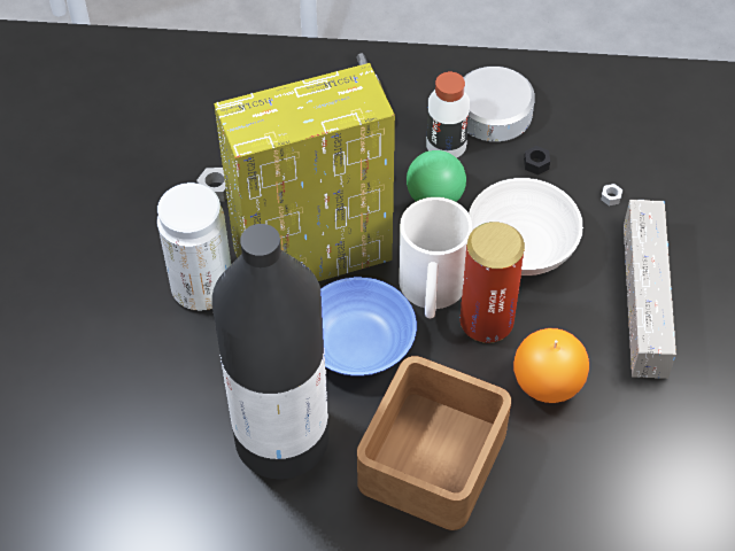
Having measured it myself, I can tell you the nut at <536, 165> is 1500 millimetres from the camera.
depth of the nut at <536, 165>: 1500 millimetres.
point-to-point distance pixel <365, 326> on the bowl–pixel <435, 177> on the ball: 169 millimetres.
